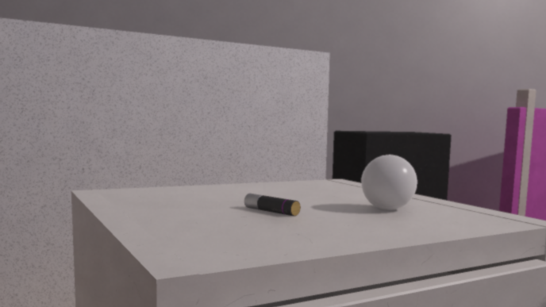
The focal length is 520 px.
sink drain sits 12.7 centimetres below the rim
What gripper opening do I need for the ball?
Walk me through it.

Depth ≈ 36.7 cm
Edge pixels: (369, 202), (408, 163)
Span in the image = √((408 - 369)² + (202 - 163)²) = 55 px
True span = depth · span in the image / focal length = 36.7 · 55 / 520 = 3.9 cm
